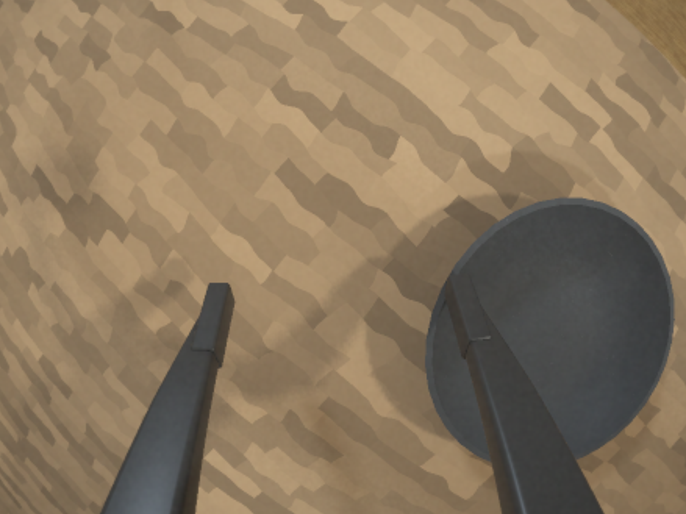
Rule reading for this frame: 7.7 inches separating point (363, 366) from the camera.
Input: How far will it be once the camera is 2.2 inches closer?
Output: 5.5 inches
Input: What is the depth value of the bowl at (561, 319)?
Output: 7.1 inches
